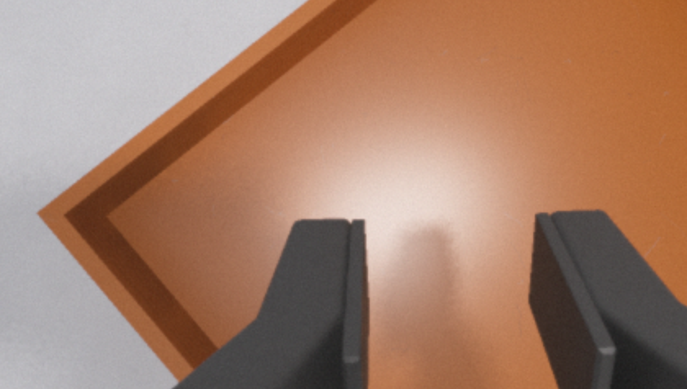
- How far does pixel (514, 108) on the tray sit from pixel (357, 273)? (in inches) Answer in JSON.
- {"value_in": 4.2}
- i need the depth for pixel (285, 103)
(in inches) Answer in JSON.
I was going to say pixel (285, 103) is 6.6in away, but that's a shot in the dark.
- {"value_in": 6.9}
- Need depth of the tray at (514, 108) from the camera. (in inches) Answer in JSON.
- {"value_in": 7}
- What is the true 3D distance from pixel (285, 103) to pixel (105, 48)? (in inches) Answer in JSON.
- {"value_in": 2}
